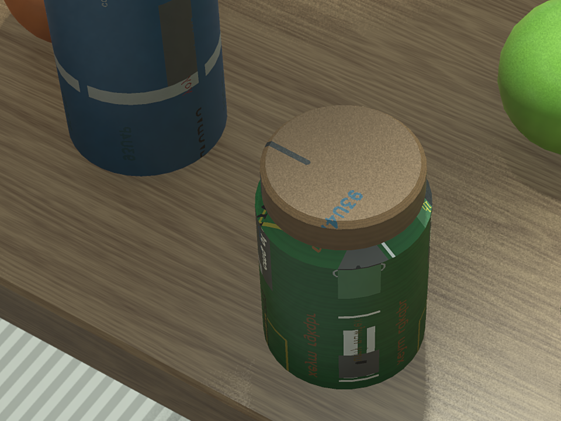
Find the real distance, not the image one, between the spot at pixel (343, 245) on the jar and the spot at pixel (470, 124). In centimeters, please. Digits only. 17.2
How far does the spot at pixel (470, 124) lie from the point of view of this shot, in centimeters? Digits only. 70.6
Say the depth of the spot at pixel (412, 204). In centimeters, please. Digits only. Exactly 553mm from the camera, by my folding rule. 55.3
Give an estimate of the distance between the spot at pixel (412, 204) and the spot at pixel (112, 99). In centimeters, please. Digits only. 15.3
